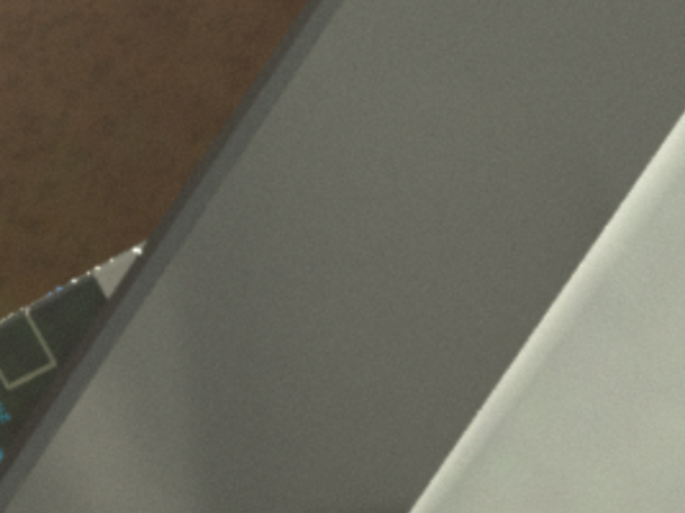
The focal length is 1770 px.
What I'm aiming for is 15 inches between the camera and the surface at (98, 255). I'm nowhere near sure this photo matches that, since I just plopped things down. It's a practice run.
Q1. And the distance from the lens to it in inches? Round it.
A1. 16 inches.

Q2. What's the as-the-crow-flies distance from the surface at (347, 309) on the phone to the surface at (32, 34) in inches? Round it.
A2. 5 inches.

